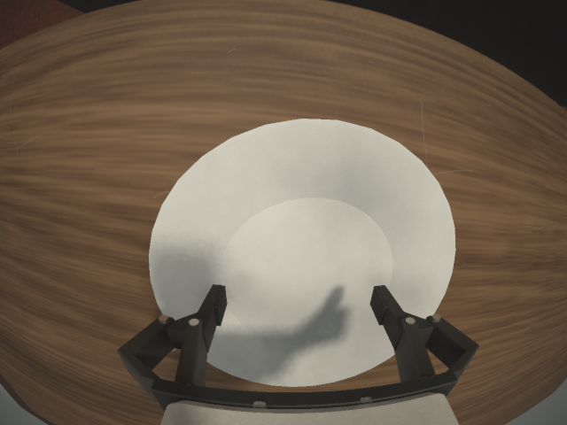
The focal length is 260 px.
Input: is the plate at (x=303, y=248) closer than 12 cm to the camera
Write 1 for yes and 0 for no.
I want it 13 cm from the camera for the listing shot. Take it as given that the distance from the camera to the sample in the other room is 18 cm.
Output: 0
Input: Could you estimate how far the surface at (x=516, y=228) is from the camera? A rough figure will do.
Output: 18 cm
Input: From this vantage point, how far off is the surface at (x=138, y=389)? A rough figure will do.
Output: 23 cm
